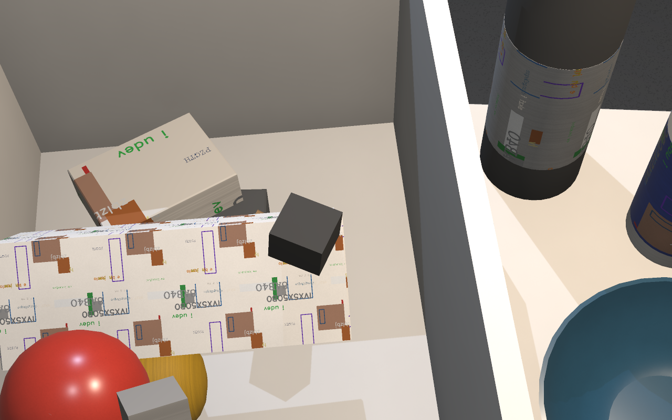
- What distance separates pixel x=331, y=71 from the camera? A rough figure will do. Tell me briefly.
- About 73 cm.
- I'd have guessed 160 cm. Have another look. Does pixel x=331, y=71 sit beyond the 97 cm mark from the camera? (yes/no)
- No.
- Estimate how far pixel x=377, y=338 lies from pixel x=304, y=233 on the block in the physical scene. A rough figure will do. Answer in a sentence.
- It comes to 18 cm.
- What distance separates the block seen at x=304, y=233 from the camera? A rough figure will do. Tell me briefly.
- 53 cm.
